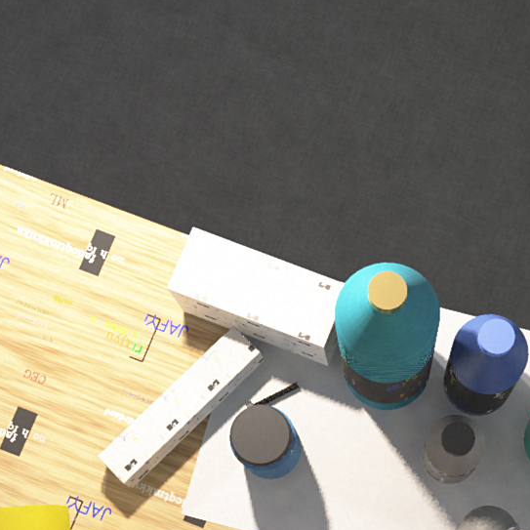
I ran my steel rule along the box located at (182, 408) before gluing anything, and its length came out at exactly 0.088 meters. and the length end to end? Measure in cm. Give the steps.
Real size ~ 8.8 cm (as stated)
Answer: 8.8 cm
